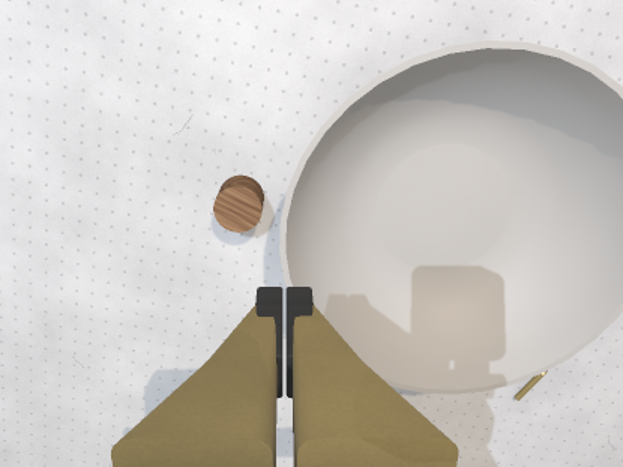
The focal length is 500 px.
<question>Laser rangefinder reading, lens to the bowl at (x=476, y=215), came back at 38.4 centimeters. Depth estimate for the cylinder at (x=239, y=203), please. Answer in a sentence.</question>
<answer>In camera coordinates, the cylinder at (x=239, y=203) has a depth of 34.9 centimeters.</answer>
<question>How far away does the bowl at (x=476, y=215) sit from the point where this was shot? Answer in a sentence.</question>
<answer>The depth at the bowl at (x=476, y=215) is 38.4 centimeters.</answer>
